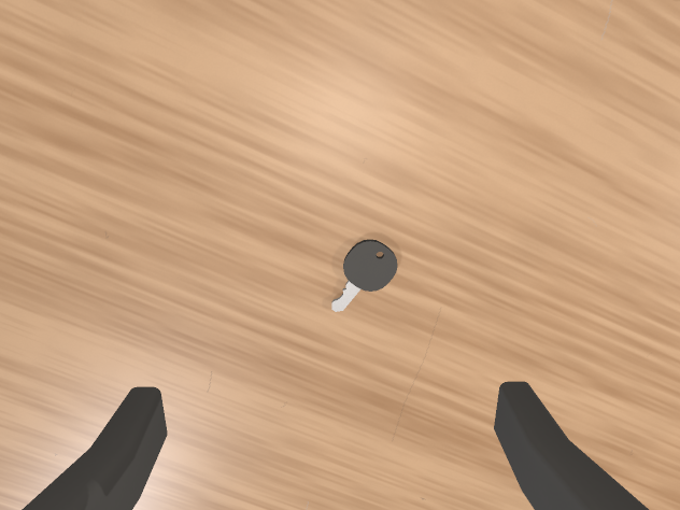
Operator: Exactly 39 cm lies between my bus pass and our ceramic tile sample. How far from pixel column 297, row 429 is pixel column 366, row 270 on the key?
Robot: The distance is about 11.1 cm.
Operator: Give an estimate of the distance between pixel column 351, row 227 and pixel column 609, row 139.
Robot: It comes to 13 cm.
